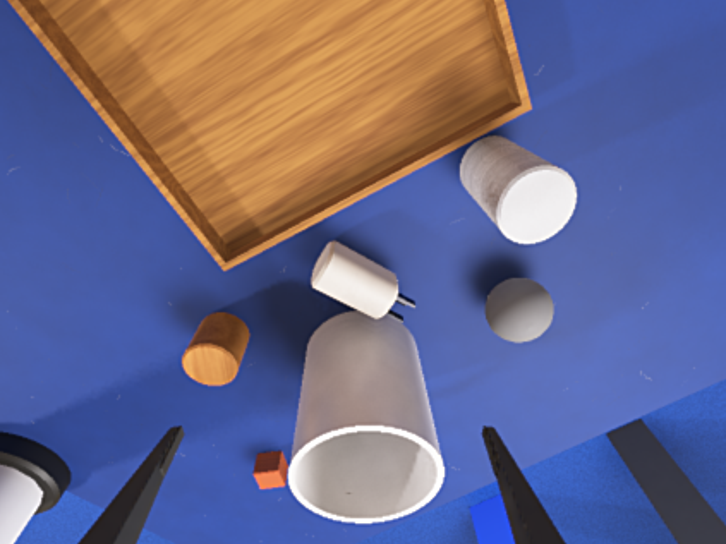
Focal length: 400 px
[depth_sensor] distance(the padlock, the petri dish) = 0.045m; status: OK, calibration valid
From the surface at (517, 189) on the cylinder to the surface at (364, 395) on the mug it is 0.117m.
